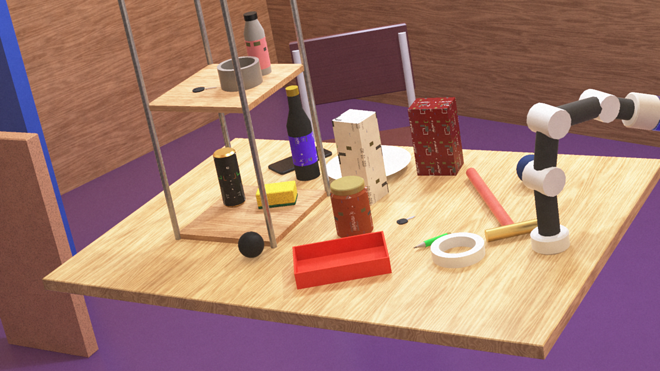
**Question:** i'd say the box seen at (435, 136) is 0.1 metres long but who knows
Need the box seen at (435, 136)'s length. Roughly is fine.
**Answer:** Approx. 0.2 metres

